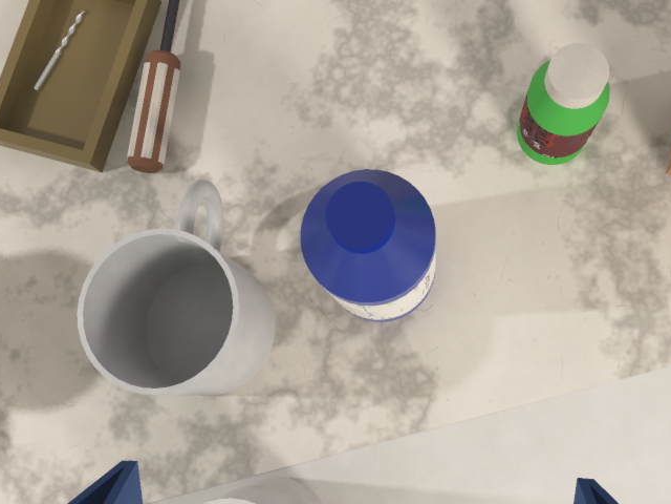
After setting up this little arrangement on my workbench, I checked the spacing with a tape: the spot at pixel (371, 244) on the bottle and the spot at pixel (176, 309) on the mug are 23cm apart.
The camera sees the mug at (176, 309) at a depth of 59cm.
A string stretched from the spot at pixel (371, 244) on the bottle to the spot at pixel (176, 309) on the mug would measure 23cm.
